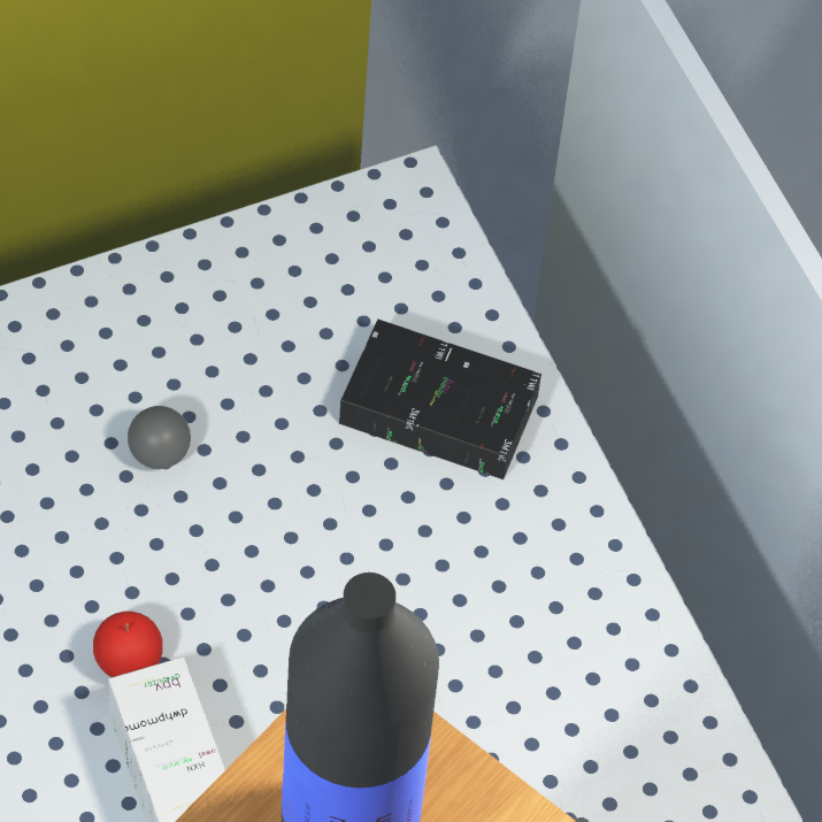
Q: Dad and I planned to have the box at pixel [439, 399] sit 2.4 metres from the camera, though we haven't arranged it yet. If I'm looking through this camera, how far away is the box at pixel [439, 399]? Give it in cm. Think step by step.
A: True size: about 10.4 cm
Opposite edges: (421, 450), (457, 345)
Size in the image = sqrt((457 - 421)^2 + (450 - 345)^2) = 111 px
Focal length: about 3410 px
Depth = focal length * true size / size in the image = 3410 * 10.4 / 111 = 319.5 cm
